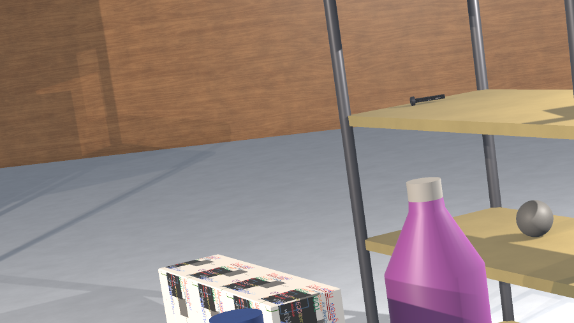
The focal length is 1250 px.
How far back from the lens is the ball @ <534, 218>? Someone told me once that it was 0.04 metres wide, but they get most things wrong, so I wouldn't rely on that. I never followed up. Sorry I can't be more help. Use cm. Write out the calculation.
True span ≈ 4.2 cm
Opposite edges: (518, 226), (551, 210)
Apparent span = √((551 - 518)² + (226 - 210)²) = 37 px
Distance from the camera = focal length · true span / apparent span = 1250 · 4.2 / 37 = 141.9 cm
